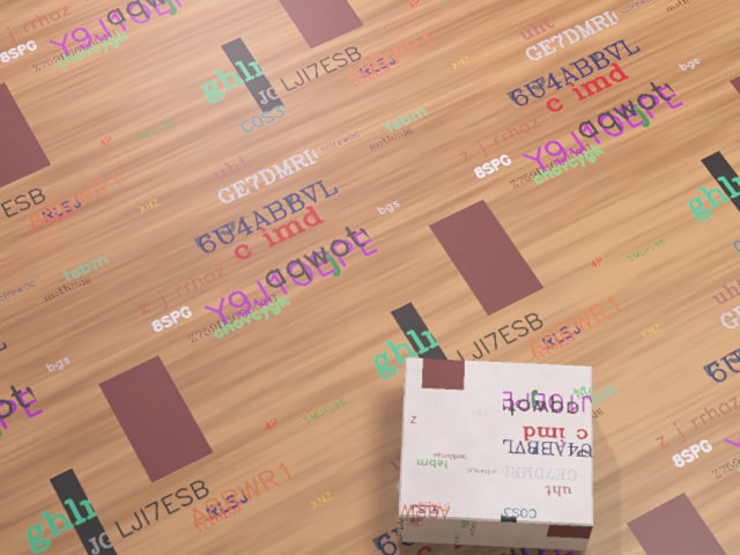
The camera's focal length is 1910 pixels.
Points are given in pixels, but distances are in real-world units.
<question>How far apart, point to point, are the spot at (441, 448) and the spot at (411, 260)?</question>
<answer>around 111 millimeters</answer>
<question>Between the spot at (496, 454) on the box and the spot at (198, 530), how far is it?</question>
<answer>around 131 millimeters</answer>
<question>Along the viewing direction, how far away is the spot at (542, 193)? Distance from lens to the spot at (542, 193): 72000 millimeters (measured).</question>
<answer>It looks closer to 897 millimeters, so I'd double-check that 72000 millimeters.</answer>
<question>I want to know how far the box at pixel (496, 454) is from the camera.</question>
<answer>around 800 millimeters</answer>
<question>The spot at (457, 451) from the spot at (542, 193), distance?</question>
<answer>around 155 millimeters</answer>
